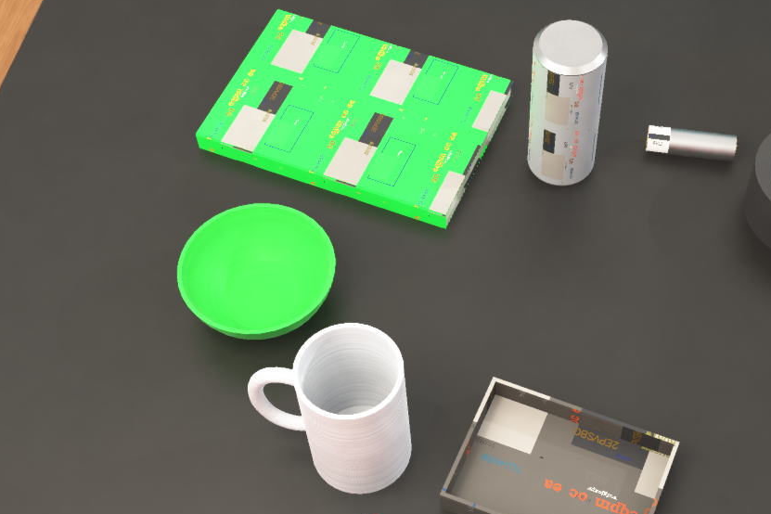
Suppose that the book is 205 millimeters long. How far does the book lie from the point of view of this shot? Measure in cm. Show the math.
Physical size = 20.5 cm (your figure)
Endpoints: (234, 74), (481, 155)
Size in pixels = √((481 - 234)² + (155 - 74)²) = 260 px
Focal length ≈ 1300 px
Depth = focal length · physical size / size in pixels = 1300 · 20.5 / 260 = 102.5 cm
